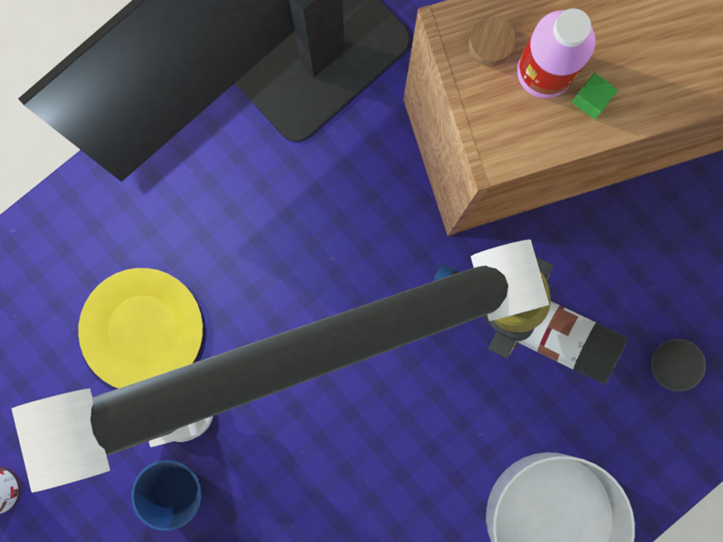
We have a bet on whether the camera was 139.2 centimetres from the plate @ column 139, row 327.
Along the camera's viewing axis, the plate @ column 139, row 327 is 140 centimetres out.
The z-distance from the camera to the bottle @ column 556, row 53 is 95 centimetres.
